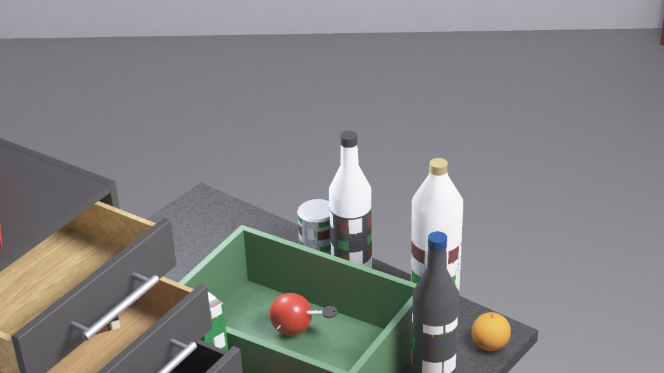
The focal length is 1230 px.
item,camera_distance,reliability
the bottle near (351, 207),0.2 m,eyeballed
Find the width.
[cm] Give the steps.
Distance ~ 220.9 cm
Edges: (329, 200), (370, 199)
Span in the image = sqrt((370 - 329)**2 + (200 - 199)**2) = 41 px
Actual span = distance * span in the image / focal length = 220.9 * 41 / 1230 = 7.4 cm
